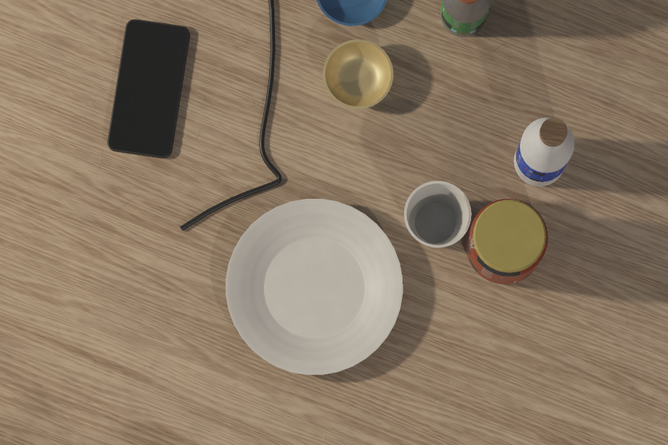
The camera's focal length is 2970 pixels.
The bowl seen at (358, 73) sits 350cm from the camera.
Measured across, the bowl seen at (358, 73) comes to 8cm.
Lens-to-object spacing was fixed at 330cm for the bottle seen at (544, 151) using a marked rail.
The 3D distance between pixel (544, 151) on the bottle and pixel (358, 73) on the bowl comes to 29cm.
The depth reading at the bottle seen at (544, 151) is 330cm.
